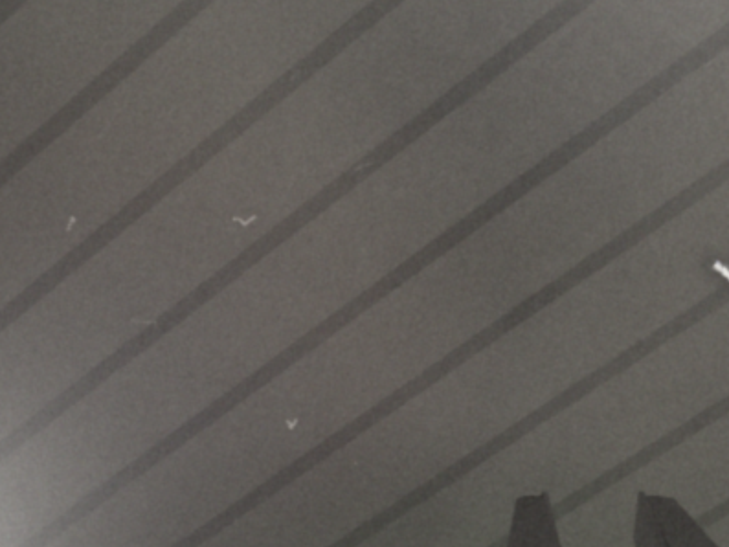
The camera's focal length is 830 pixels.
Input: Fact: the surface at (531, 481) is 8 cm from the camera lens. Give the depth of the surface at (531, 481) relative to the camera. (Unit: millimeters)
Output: 80 mm
